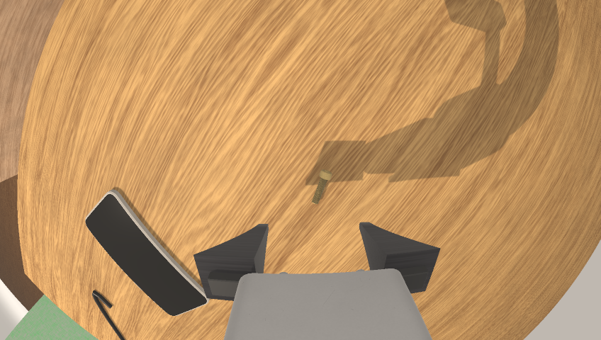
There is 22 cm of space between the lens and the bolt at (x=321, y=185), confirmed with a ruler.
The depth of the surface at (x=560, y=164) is 23.9 cm.
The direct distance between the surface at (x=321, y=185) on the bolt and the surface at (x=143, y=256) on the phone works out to 22.1 cm.
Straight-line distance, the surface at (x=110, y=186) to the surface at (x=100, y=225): 5.5 cm.
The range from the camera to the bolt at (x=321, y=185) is 22 cm.
